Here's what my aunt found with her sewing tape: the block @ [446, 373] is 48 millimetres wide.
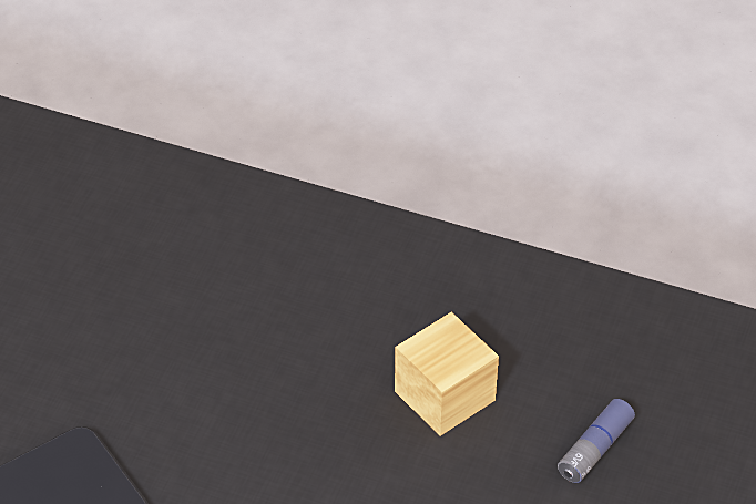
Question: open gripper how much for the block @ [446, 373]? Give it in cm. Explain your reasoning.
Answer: Real size ≈ 4.8 cm (given)
So the width is 4.8 cm.
